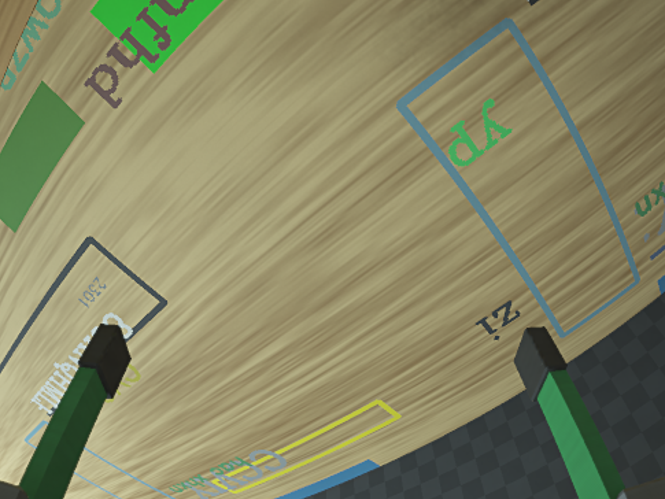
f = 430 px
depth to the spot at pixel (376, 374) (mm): 197
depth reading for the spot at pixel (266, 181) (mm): 148
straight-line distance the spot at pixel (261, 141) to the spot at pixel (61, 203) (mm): 86
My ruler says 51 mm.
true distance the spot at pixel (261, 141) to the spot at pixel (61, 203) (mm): 51
